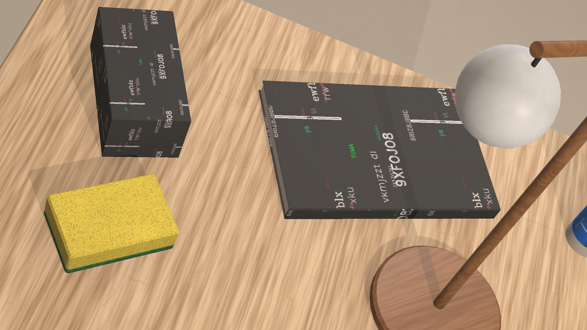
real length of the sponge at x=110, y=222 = 107 millimetres.
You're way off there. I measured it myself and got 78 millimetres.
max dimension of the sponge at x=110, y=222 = 78 millimetres.
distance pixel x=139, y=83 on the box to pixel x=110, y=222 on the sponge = 104 millimetres.
